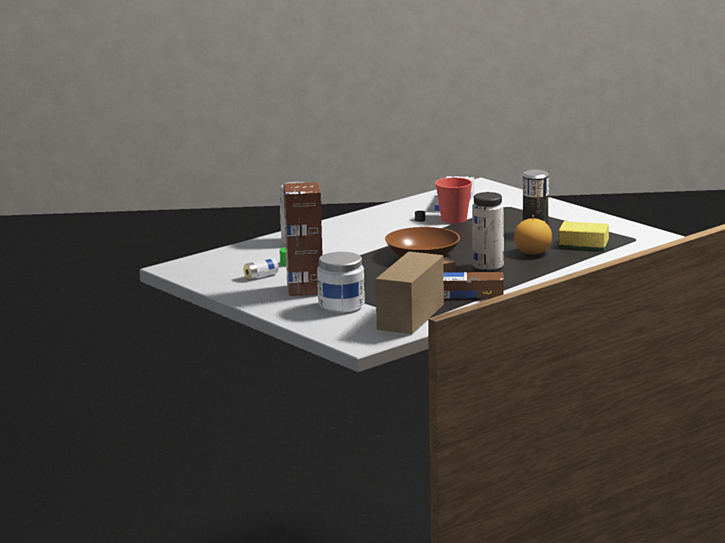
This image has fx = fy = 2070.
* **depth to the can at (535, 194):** 4.17 metres
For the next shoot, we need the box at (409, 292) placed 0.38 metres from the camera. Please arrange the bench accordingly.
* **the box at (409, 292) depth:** 3.68 metres
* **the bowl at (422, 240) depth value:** 4.17 metres
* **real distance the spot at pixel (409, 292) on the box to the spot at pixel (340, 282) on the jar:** 0.17 metres
